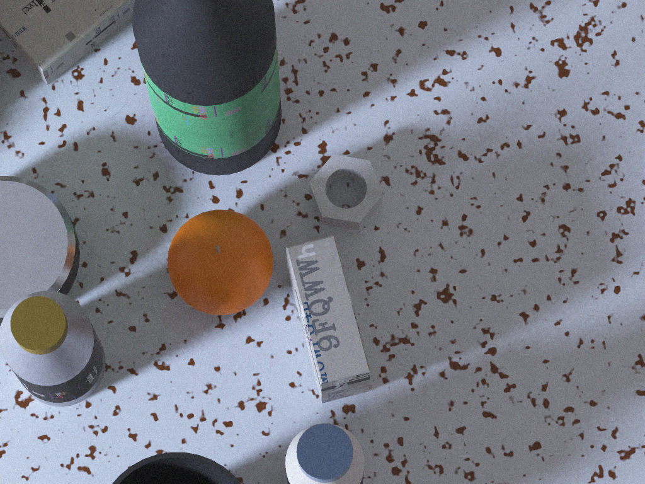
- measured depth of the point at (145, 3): 4 ft
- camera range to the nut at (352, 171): 5 ft
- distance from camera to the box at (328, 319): 5 ft
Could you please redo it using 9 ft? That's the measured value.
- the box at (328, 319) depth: 9 ft
